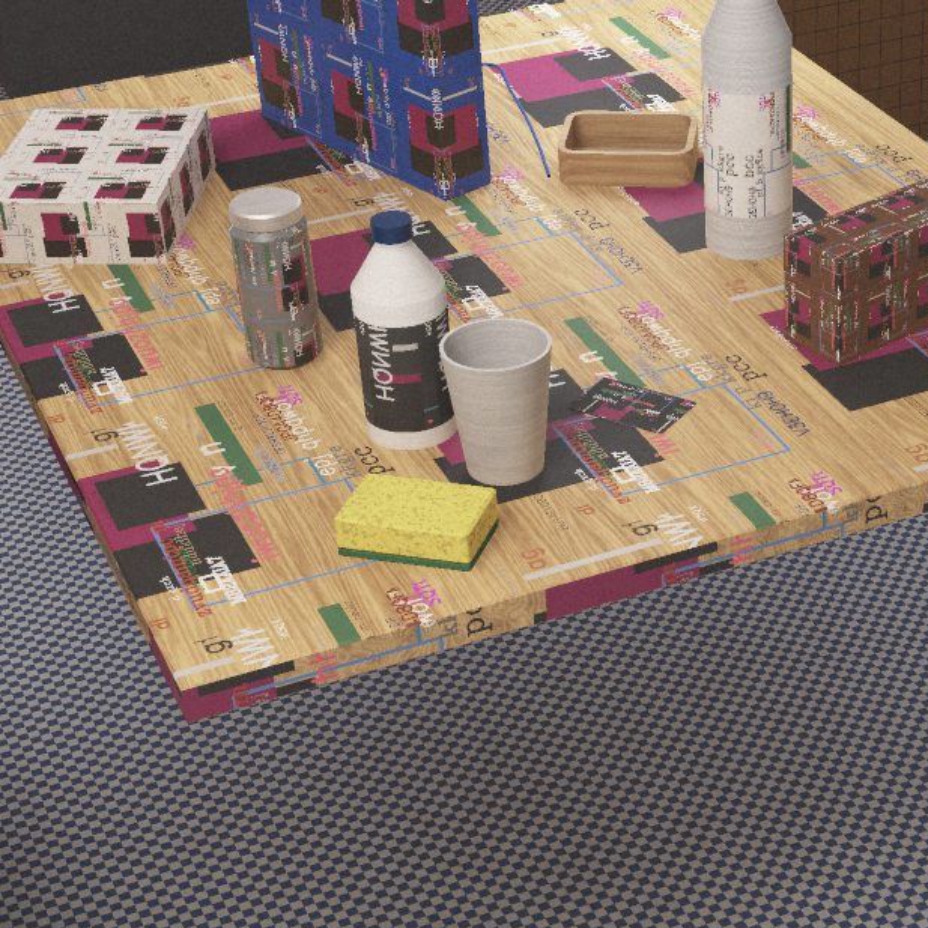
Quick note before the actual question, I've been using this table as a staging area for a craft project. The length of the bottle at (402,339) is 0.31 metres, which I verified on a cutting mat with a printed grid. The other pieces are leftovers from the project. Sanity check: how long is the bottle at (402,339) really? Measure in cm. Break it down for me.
Real span ≈ 31.0 cm (your figure)
There's nothing to calculate: the length is 31.0 cm.
